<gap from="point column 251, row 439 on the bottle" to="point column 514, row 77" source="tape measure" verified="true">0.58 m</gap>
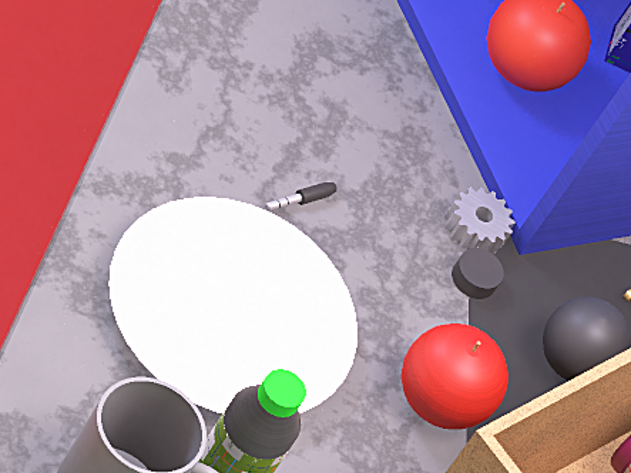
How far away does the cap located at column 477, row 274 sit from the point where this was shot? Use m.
3.91
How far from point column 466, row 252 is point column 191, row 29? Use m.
0.33
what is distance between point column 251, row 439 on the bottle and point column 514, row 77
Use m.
0.58
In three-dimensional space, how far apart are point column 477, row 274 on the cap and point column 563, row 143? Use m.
0.2
